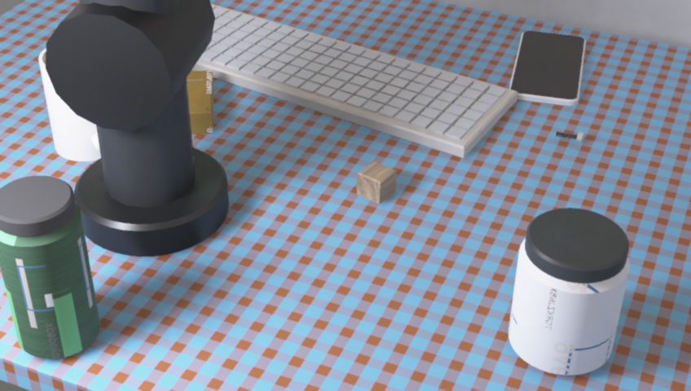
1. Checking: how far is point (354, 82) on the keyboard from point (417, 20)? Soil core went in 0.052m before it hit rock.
0.2m or so.
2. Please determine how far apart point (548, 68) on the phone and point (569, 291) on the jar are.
About 0.48m.
